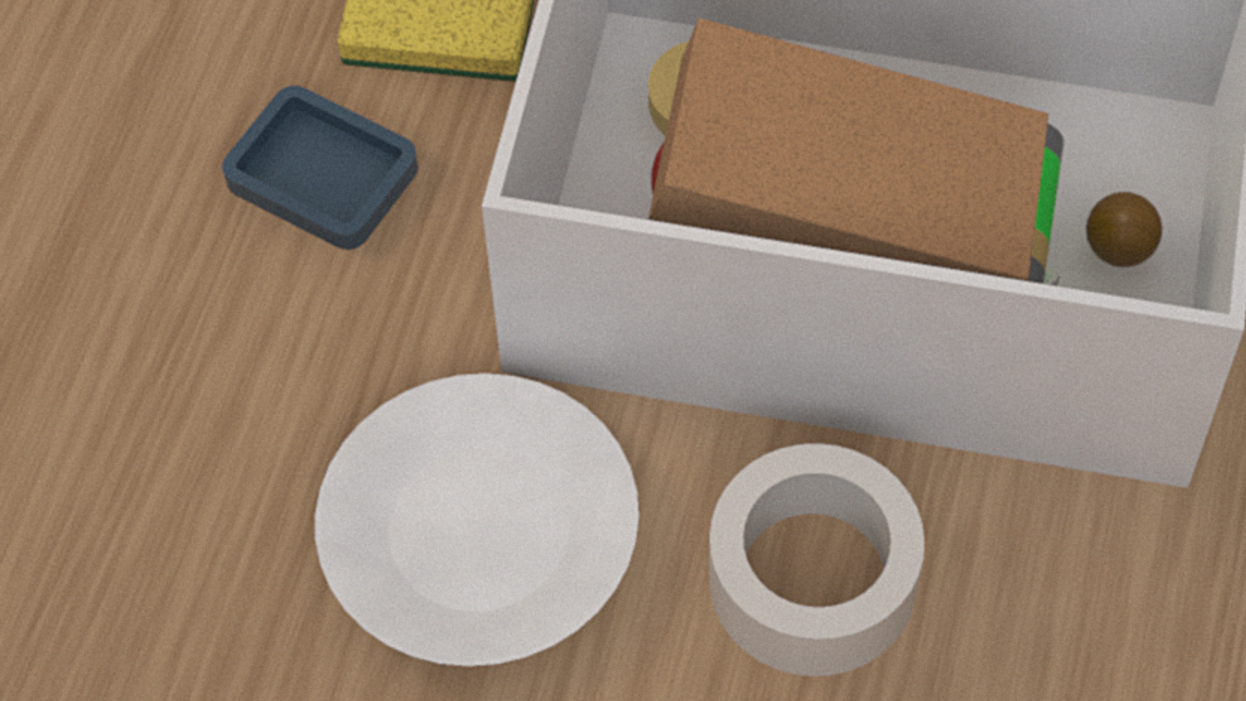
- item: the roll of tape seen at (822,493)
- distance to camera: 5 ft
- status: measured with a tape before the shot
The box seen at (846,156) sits 5 ft from the camera.
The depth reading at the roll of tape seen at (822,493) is 5 ft.
